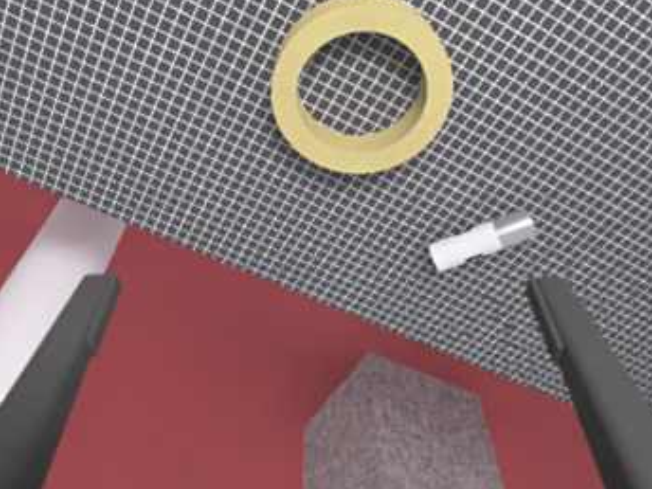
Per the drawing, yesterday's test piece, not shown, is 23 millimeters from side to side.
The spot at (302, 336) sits 1813 millimeters from the camera.
